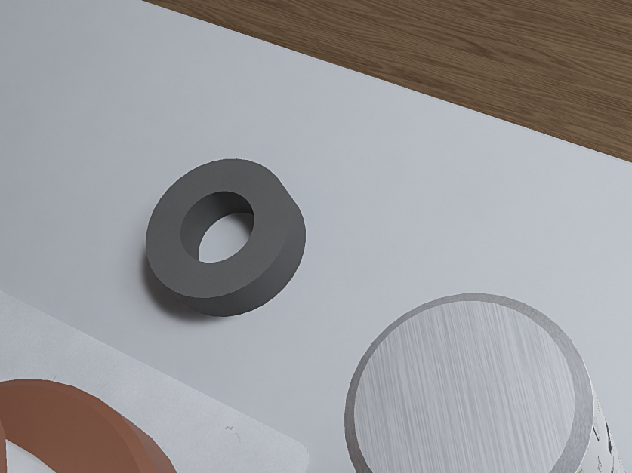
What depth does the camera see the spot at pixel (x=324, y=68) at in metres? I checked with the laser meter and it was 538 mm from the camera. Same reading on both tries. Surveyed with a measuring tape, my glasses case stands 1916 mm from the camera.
Based on your figure, 0.538m.
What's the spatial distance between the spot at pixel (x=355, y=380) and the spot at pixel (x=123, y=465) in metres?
I get 0.139m.
